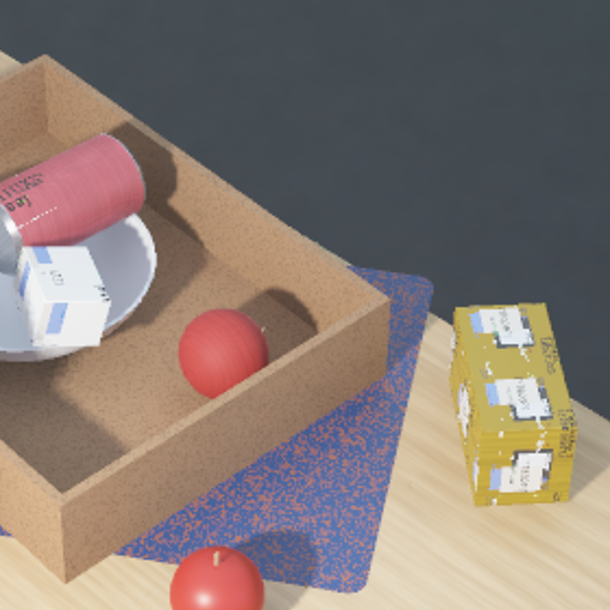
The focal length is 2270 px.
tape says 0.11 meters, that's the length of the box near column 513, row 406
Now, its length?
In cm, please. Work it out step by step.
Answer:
Physical span = 11.0 cm (from the question)
There's nothing to calculate: the length is 11.0 cm.
